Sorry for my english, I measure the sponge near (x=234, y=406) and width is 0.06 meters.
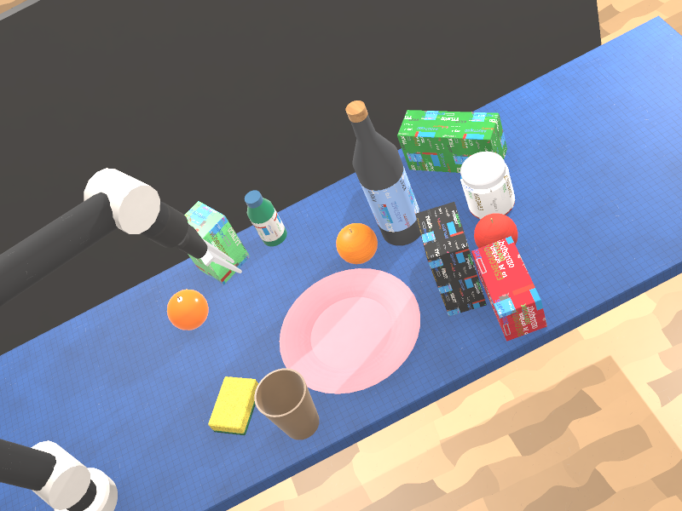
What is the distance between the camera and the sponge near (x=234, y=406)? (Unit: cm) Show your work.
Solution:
True size = 6.0 cm (as stated)
Edge pixels: (217, 399), (252, 411)
Size in the image = √((252 - 217)² + (411 - 399)²) = 37 px
Focal length ≈ 940 px
Depth = focal length × true size / size in the image = 940 × 6.0 / 37 = 152.4 cm
